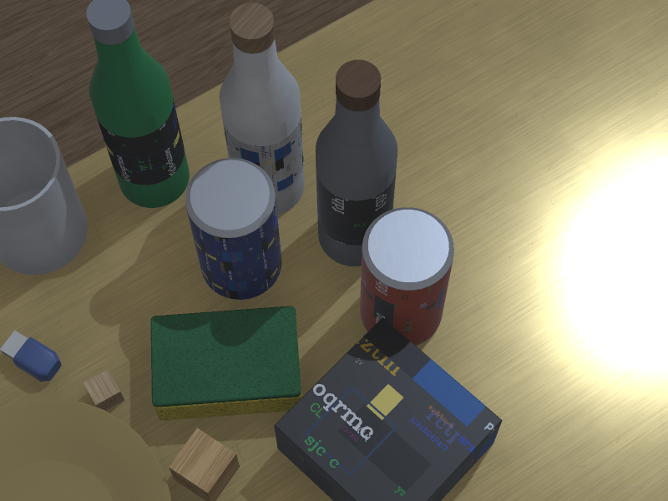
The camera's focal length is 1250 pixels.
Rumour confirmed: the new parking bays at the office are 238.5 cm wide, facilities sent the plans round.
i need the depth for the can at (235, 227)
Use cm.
89.8

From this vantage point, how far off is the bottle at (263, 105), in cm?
89.9

